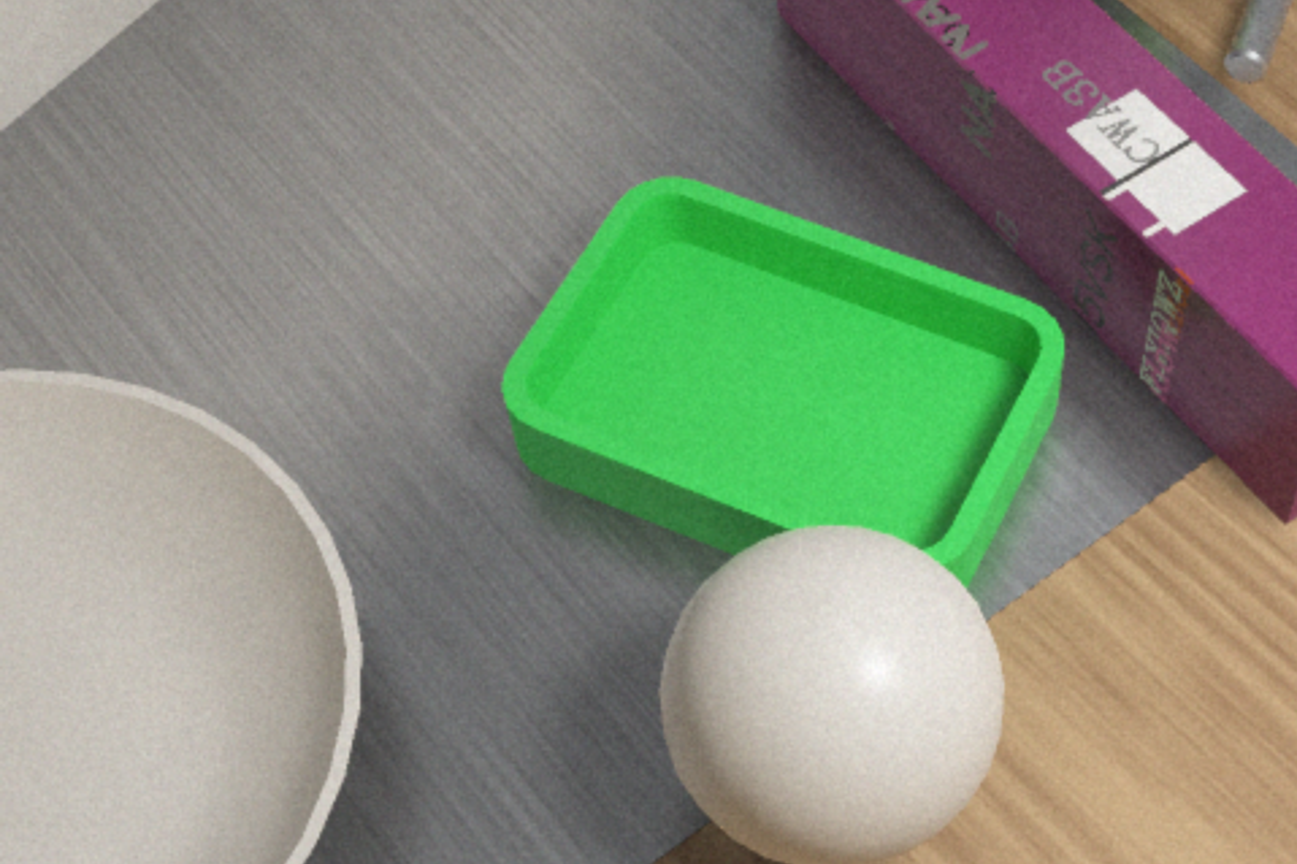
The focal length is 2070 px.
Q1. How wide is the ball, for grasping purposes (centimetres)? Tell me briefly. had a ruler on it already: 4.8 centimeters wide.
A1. 4.8 cm

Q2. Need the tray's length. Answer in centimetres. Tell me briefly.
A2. 8.6 cm end to end.

